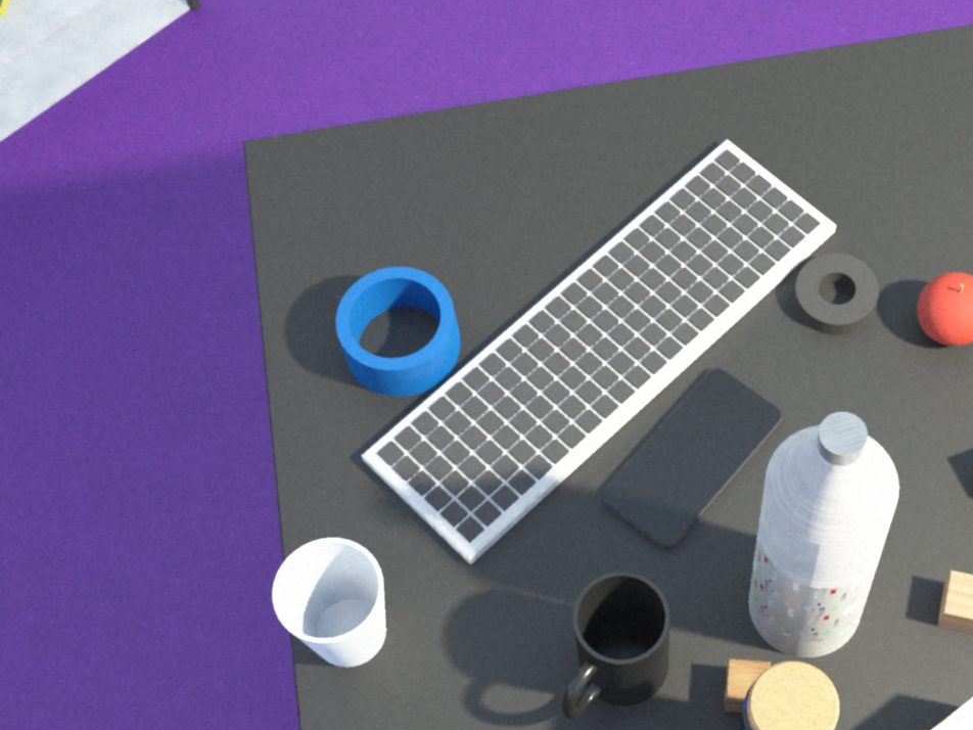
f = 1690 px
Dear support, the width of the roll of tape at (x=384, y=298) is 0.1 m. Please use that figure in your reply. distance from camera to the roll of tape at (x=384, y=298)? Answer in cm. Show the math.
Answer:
Physical size = 10.0 cm (from the question)
Edges: (341, 346), (455, 317)
Size in the image = √((455 - 341)² + (346 - 317)²) = 118 px
Depth = focal length × physical size / size in the image = 1690 × 10.0 / 118 = 143.2 cm
